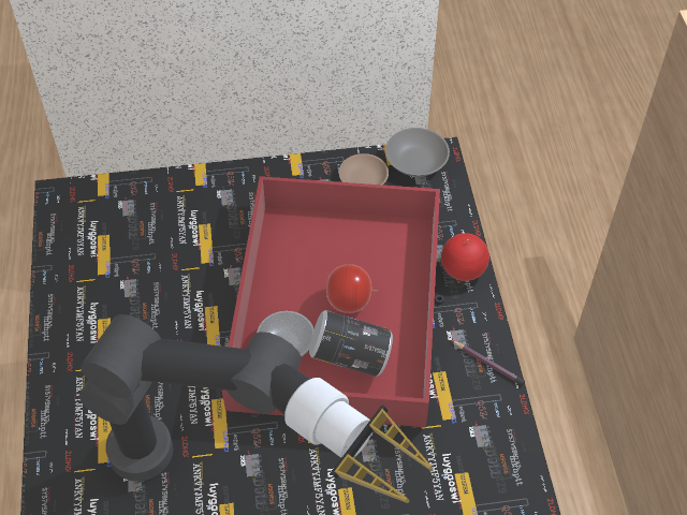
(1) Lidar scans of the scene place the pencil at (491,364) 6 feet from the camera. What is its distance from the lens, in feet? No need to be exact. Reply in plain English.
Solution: According to the information above, 6 feet.
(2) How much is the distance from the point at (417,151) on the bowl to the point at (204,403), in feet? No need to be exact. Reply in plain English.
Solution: 2 feet
